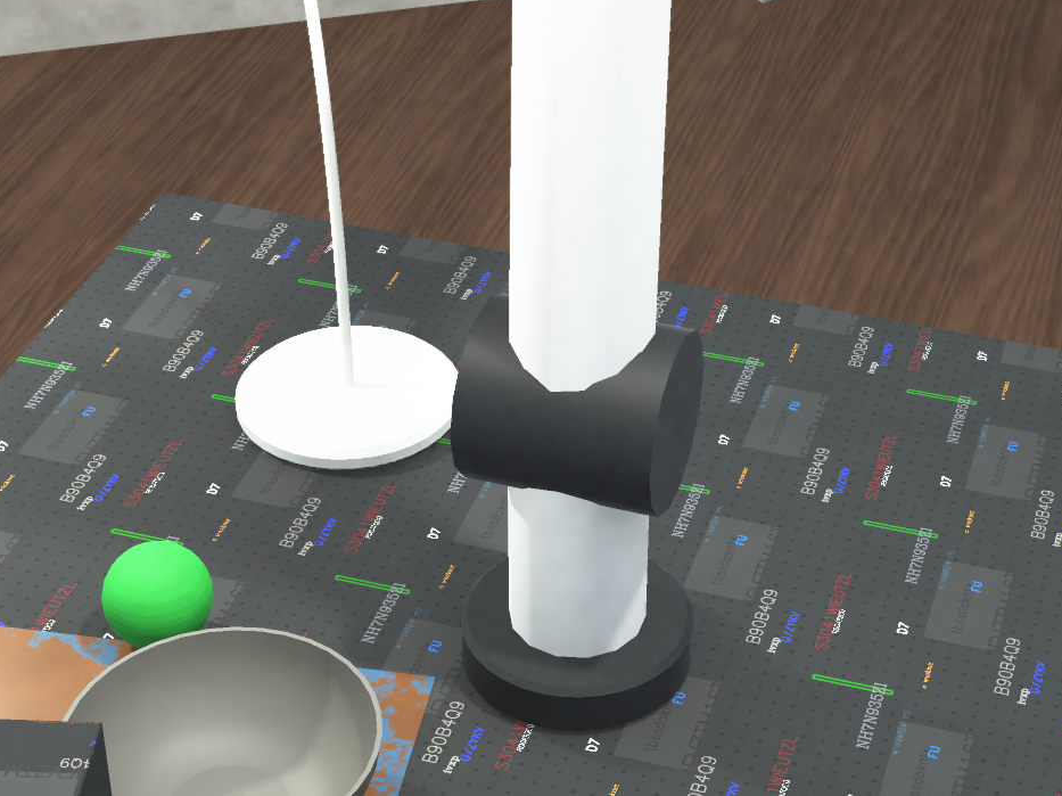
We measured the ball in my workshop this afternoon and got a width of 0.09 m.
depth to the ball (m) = 1.97
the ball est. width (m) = 0.09
